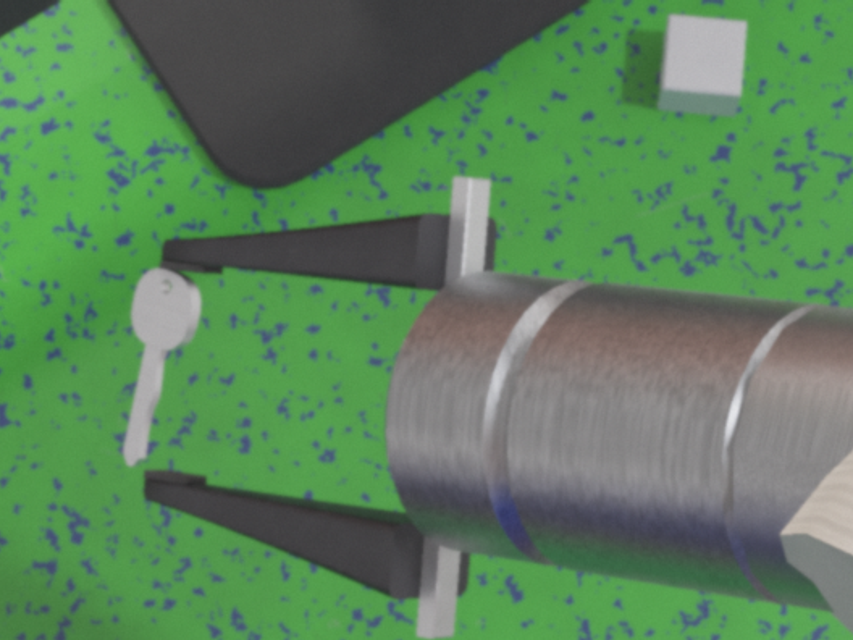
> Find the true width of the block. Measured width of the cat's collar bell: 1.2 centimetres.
About 3 centimetres
